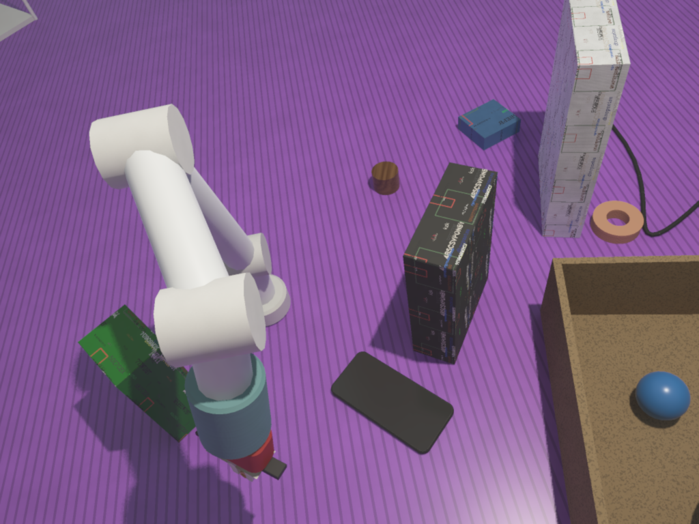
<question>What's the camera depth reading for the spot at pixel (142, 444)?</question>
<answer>73cm</answer>
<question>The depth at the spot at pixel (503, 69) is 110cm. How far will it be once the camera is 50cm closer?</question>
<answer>60cm</answer>
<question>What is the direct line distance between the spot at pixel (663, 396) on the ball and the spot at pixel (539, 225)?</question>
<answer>31.9cm</answer>
